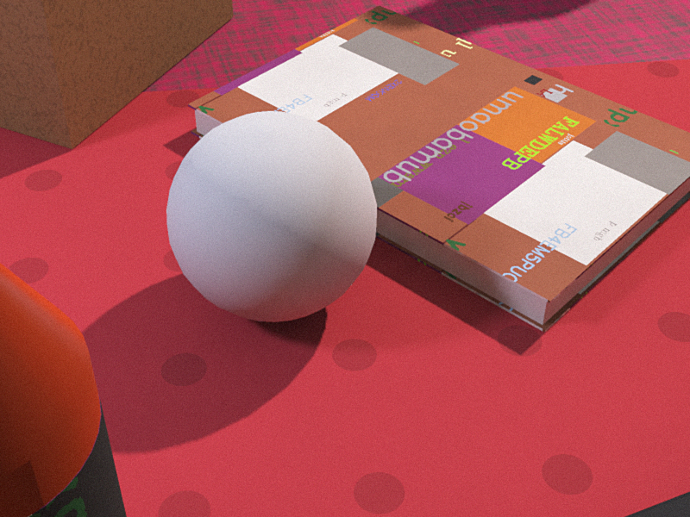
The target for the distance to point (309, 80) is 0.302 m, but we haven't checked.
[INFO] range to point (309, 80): 0.43 m
